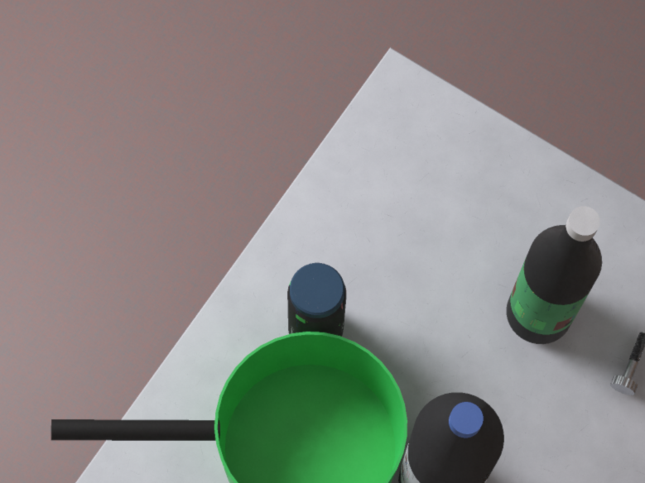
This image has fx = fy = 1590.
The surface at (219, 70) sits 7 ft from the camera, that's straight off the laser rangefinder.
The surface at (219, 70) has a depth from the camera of 7 ft.
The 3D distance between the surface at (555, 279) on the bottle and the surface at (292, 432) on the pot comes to 1 ft.
